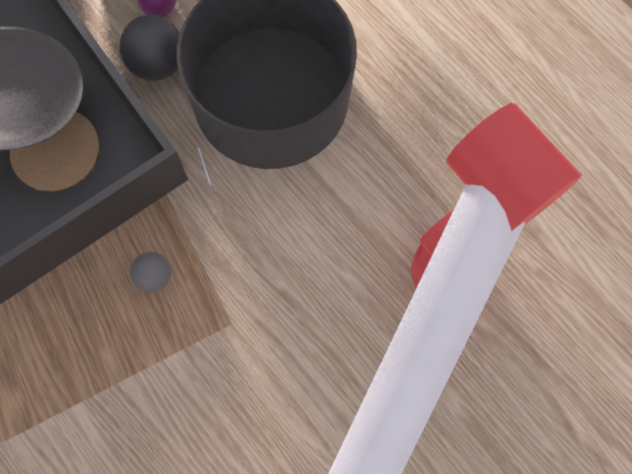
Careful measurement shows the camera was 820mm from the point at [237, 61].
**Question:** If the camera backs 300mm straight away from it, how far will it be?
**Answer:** It works out to 1120mm.

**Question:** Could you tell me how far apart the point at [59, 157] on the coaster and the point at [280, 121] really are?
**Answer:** 232mm

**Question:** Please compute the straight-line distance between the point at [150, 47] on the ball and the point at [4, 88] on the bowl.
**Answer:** I get 160mm.

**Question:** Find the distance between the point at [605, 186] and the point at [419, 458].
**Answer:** Straight line: 335mm.

